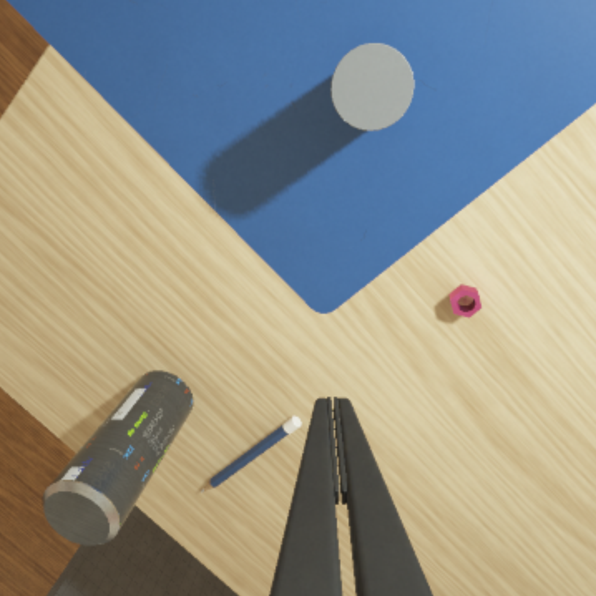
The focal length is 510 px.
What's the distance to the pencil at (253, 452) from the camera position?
The pencil at (253, 452) is at a depth of 44.2 cm.
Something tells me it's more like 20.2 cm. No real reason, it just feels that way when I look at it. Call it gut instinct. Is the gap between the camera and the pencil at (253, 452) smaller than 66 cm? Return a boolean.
true
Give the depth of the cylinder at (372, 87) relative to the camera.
The range from the camera to the cylinder at (372, 87) is 24.1 cm.
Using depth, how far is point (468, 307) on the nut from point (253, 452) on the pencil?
Measured in 3D, the distance from point (468, 307) on the nut to point (253, 452) on the pencil is 22 cm.
